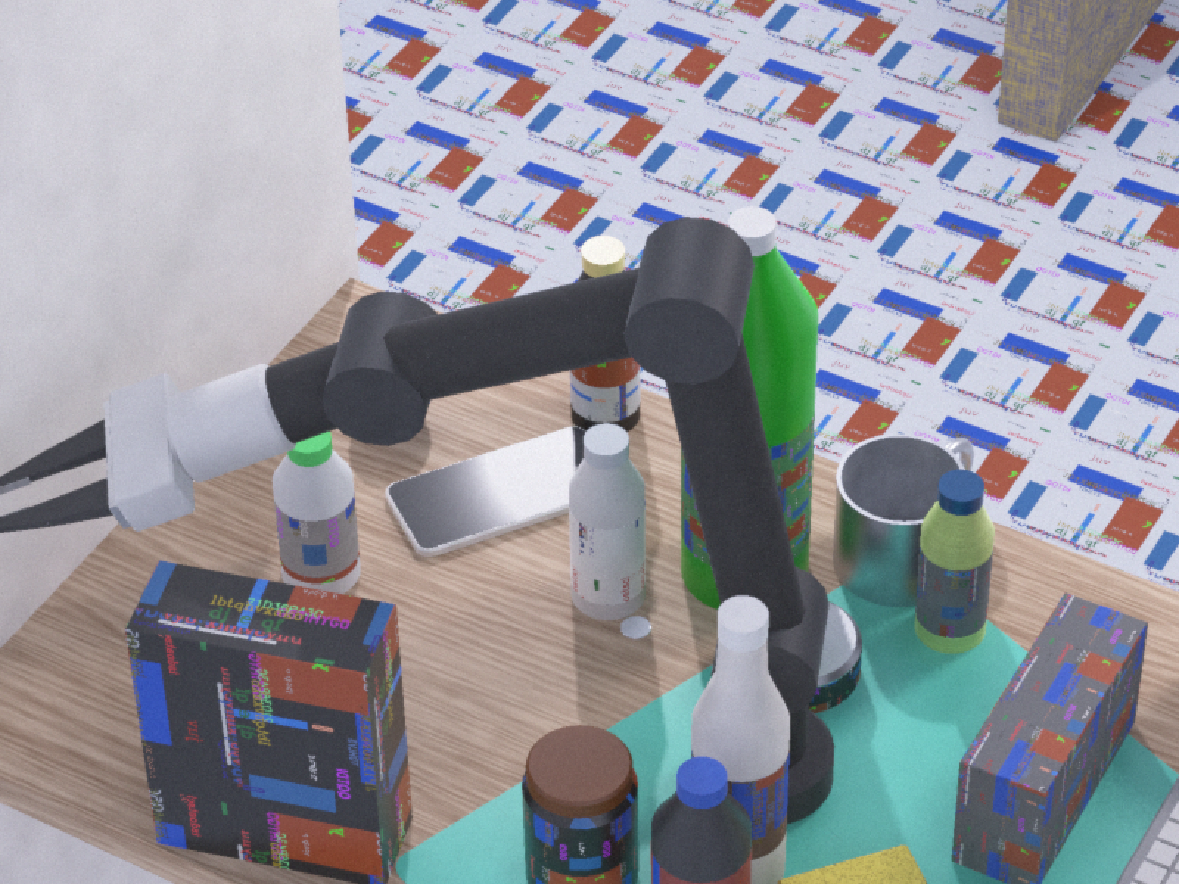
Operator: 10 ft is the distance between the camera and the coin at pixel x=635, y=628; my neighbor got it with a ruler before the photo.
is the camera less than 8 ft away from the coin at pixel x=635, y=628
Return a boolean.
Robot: false
